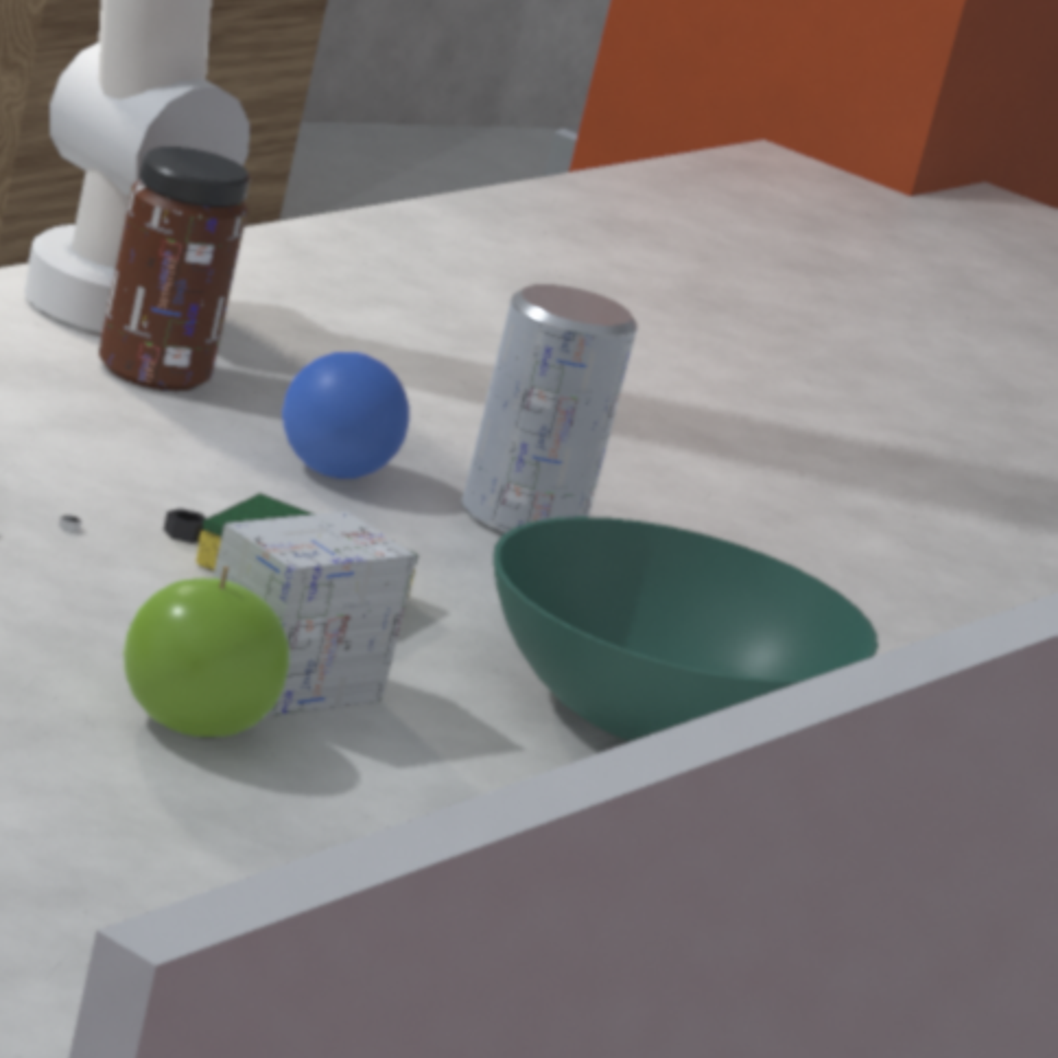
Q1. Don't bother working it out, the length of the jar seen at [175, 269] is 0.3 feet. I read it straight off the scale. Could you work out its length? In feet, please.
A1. It's 0.3 feet long.

